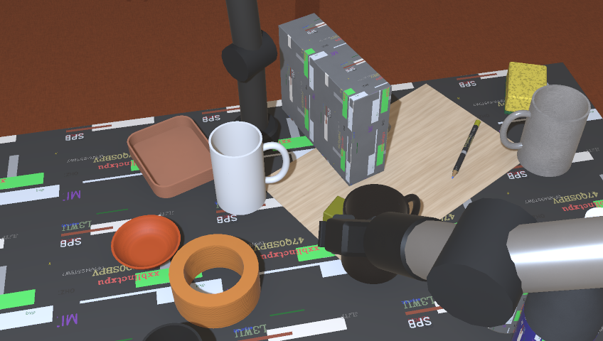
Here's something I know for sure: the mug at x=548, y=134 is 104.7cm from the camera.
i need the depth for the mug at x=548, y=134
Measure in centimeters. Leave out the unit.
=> 104.7
